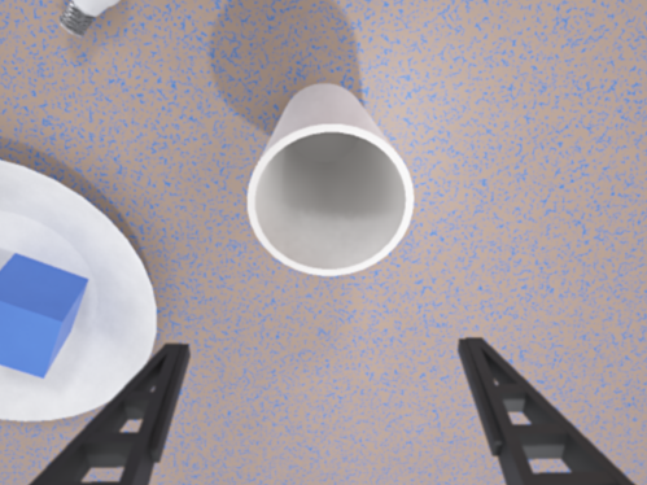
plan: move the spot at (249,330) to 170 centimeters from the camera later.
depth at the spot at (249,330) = 41.1 centimeters
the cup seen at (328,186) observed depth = 32.5 centimeters
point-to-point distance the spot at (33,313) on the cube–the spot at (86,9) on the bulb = 17.1 centimeters
